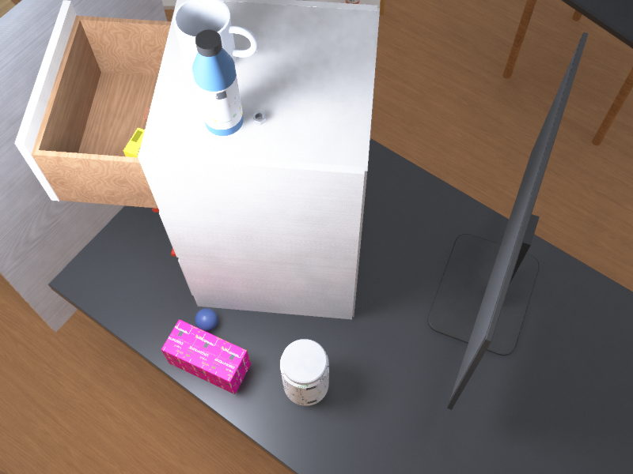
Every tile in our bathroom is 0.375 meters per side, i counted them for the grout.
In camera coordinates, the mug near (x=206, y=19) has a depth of 1.041 meters.
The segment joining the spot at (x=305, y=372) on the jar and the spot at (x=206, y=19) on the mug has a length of 0.576 meters.
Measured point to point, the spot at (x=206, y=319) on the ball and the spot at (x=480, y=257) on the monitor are 0.544 meters apart.
